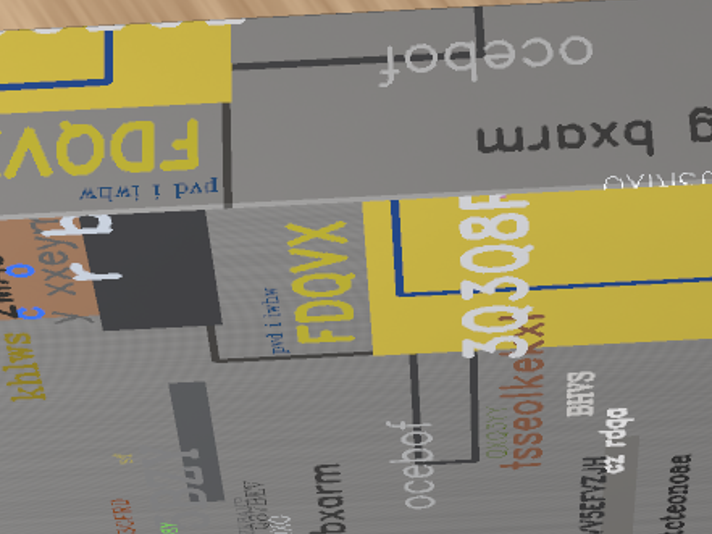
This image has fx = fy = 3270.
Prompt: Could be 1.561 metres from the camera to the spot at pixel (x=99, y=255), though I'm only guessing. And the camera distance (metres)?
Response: 0.731

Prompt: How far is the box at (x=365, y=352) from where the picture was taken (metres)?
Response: 0.772

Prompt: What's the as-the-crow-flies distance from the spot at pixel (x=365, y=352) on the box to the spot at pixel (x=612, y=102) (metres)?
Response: 0.092

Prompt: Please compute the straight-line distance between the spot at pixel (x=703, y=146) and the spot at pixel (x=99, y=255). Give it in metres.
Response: 0.137

